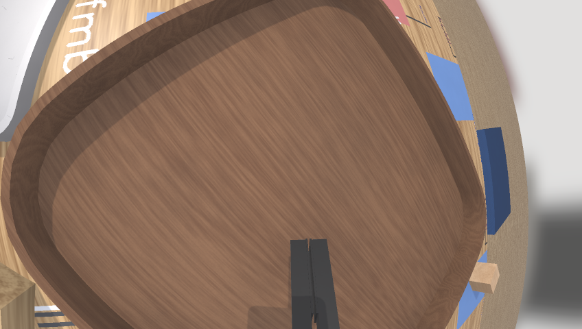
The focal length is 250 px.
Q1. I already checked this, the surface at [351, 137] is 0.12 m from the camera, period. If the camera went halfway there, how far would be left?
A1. 0.06 m

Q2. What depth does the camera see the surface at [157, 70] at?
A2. 0.082 m

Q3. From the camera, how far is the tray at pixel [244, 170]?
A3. 0.094 m

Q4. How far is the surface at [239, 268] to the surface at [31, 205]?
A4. 0.081 m

